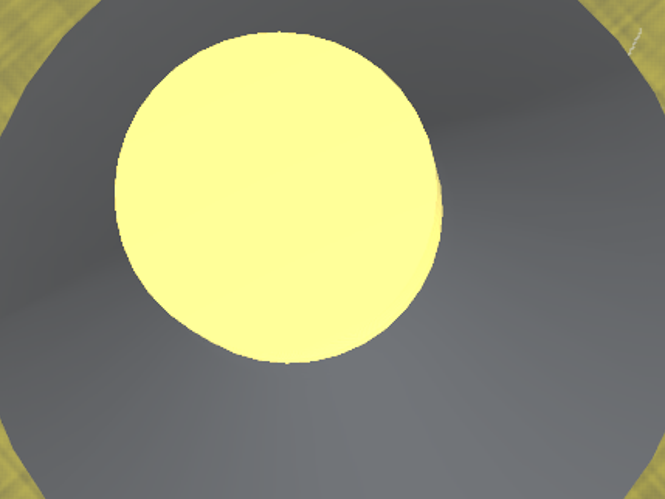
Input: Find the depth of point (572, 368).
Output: 31.7 cm
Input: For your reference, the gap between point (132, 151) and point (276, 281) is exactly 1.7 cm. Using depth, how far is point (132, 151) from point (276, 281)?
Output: 1.7 cm
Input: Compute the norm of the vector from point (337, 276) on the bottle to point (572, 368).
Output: 5.5 cm
